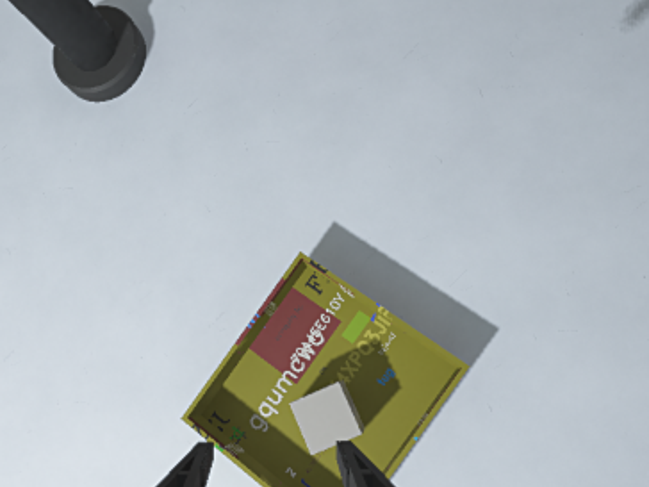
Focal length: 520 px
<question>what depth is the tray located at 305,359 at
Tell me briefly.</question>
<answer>422 millimetres.</answer>
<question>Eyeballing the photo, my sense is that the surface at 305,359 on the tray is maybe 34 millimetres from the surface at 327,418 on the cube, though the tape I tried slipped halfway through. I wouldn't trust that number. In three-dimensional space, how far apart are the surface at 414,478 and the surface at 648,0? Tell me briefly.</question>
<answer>Looks like 424 millimetres.</answer>
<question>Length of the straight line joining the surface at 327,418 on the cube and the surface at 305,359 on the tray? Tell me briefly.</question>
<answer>It comes to 64 millimetres.</answer>
